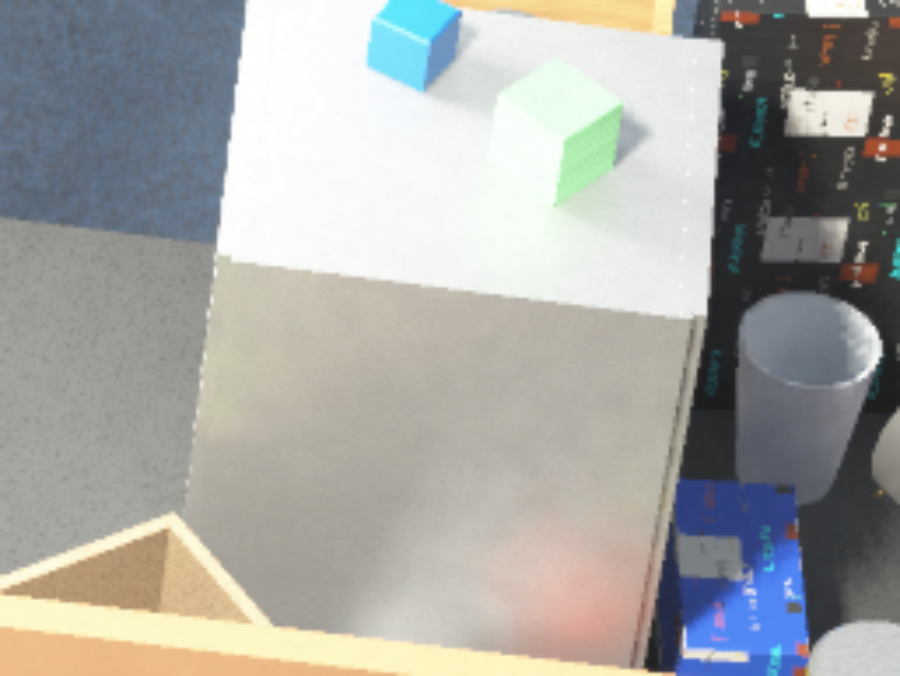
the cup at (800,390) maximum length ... 0.1 m
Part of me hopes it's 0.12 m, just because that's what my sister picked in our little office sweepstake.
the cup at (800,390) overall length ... 0.1 m
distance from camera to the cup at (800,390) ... 4.39 m
